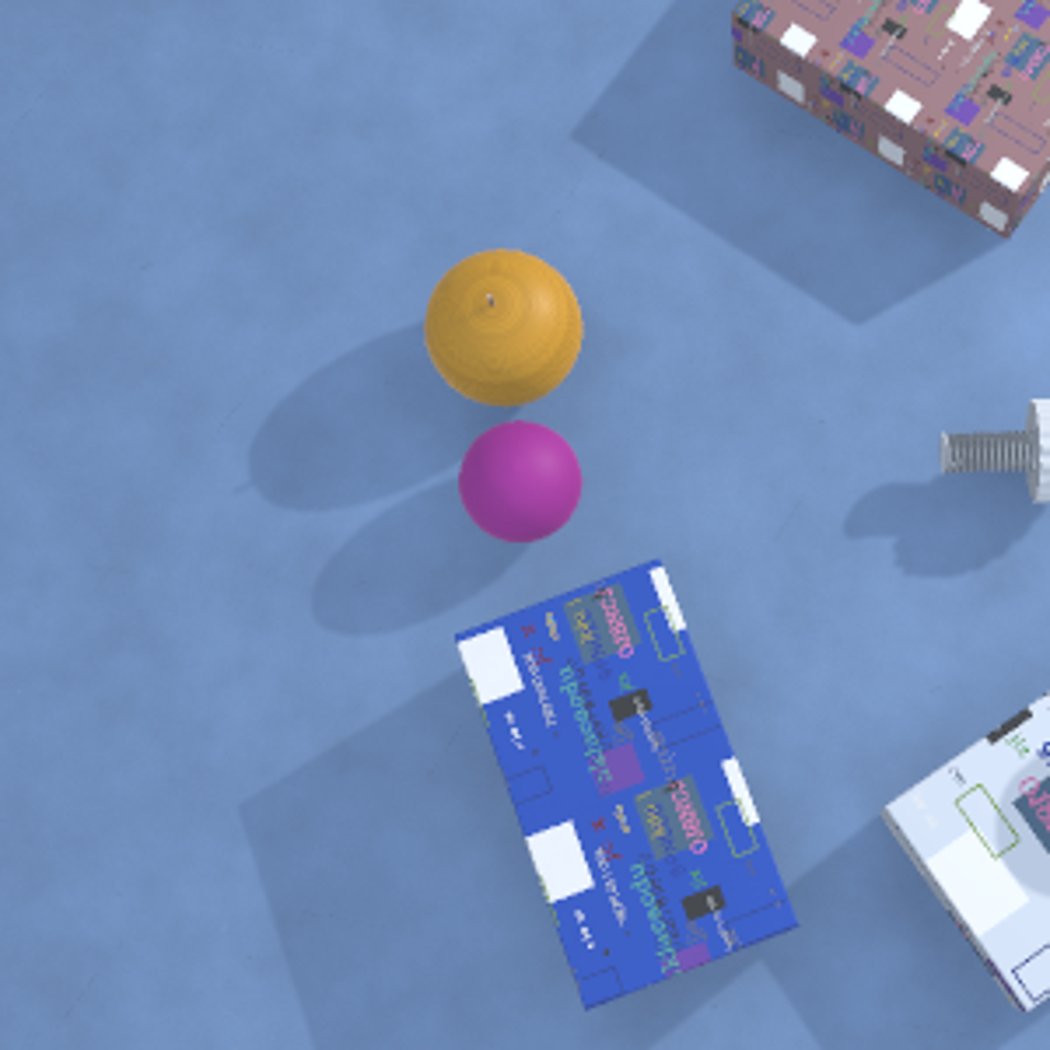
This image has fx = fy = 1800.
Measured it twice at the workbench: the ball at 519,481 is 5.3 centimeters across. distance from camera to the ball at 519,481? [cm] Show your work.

Physical span = 5.3 cm (your figure)
Edge pixels: (460, 481), (579, 481)
Span in the image = 579 − 460 = 119 px
Depth = focal length × physical span ÷ span in the image = 1800 × 5.3 ÷ 119 = 80.2 cm
